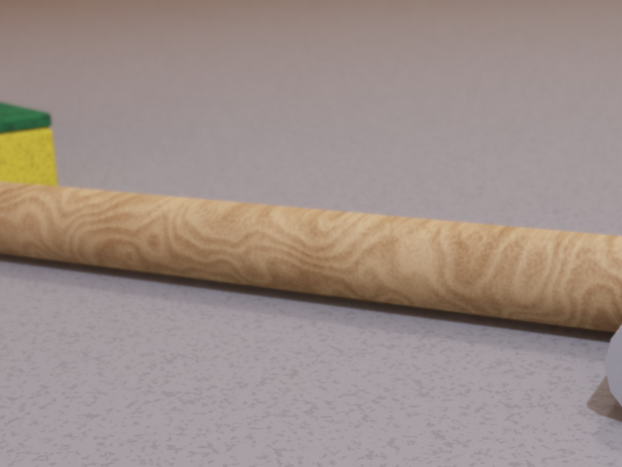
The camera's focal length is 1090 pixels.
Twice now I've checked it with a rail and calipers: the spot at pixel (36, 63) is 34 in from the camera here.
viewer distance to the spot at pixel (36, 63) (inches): 34
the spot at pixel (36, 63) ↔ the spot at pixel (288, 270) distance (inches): 26
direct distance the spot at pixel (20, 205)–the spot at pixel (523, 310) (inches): 6
